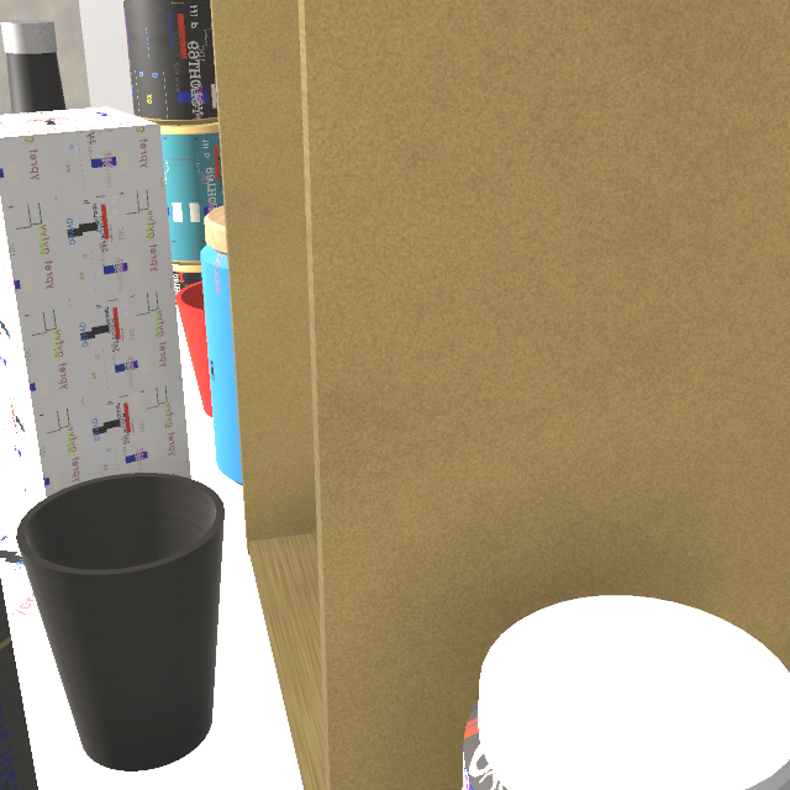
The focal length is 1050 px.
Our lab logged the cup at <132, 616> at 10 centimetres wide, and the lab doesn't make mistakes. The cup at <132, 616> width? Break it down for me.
True size ≈ 10.0 cm (as stated)
No estimate is needed, so the answer is 10.0 cm.
